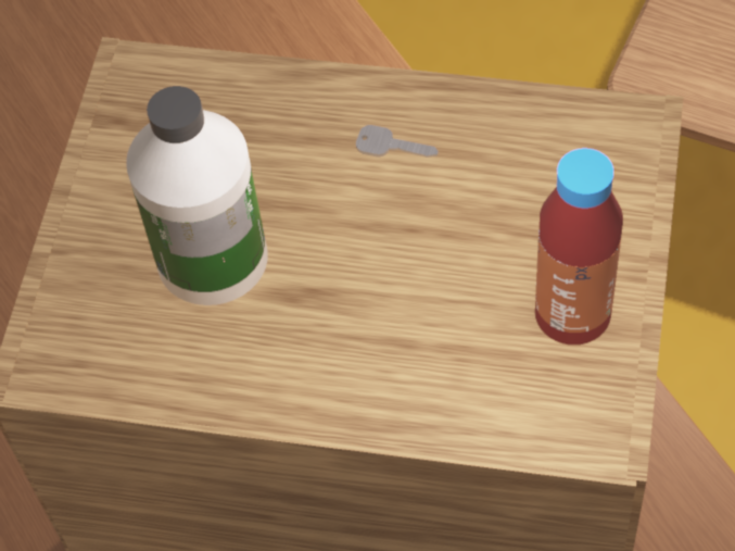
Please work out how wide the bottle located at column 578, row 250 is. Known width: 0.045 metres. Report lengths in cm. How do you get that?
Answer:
True span = 4.5 cm (from the question)
Answer: 4.5 cm
